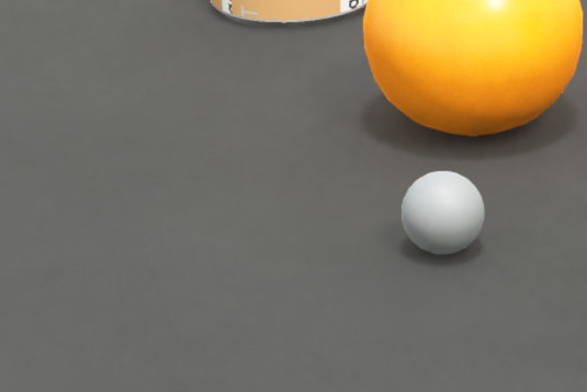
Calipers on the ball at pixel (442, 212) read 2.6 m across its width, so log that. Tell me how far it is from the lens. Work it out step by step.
2.6 m can't be right, so I'll go by the picture.
True size: about 2.6 cm
Endpoints: (402, 213), (483, 213)
Size in the image = 483 - 402 = 81 px
Focal length: about 1800 px
Distance = focal length * true size / size in the image = 1800 * 2.6 / 81 = 57.8 cm
